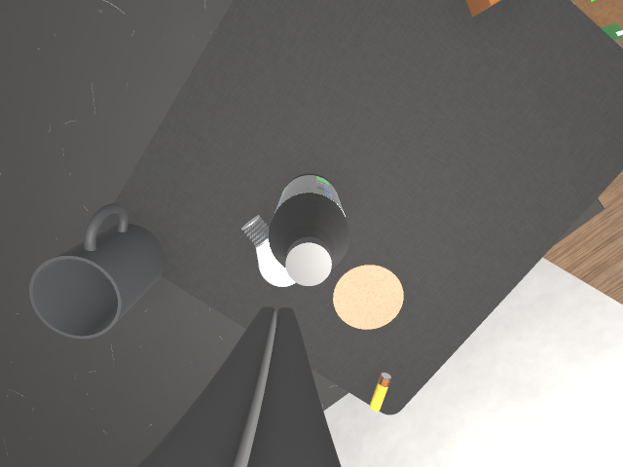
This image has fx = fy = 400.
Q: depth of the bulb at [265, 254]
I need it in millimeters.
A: 425
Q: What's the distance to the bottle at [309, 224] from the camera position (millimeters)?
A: 284
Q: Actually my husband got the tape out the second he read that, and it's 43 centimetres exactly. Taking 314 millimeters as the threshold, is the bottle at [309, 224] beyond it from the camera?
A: yes
